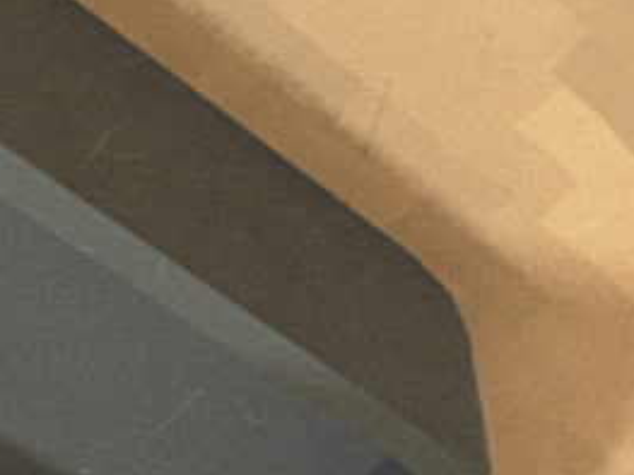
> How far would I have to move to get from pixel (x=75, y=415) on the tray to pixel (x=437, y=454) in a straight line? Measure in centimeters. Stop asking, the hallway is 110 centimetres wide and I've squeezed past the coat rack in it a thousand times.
About 8.5 centimetres
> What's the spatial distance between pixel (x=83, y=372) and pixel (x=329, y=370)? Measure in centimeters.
About 7.4 centimetres
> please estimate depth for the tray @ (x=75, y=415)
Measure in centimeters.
About 22 centimetres
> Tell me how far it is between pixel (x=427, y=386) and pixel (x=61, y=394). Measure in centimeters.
About 8 centimetres
